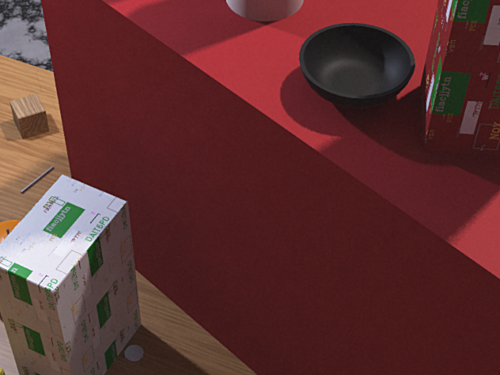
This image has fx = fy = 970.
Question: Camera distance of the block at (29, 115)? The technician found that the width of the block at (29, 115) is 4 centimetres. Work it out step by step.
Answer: True size = 4.0 cm, as given
Edge pixels: (14, 120), (45, 111)
Size in pixels = sqrt((45 - 14)**2 + (120 - 111)**2) = 32 px
Depth = focal length * true size / size in pixels = 970 * 4.0 / 32 = 121.2 cm
